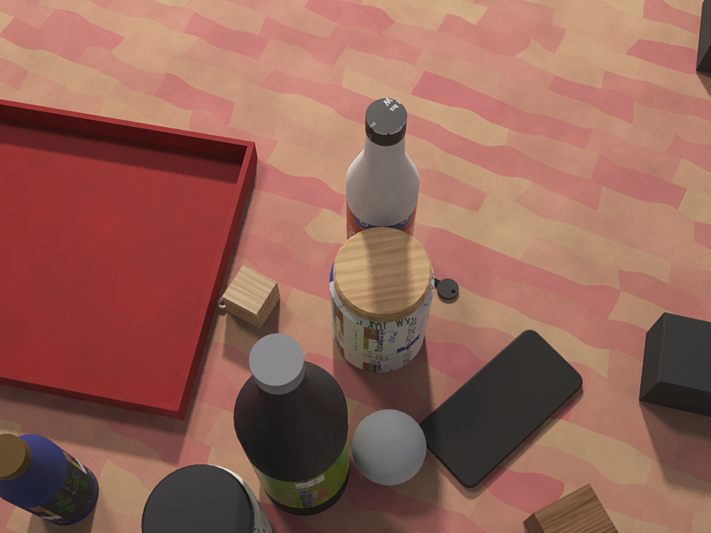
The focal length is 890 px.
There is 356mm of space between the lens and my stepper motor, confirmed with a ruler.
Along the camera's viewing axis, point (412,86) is 923mm out.
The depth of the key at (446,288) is 825mm.
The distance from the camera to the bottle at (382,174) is 677mm.
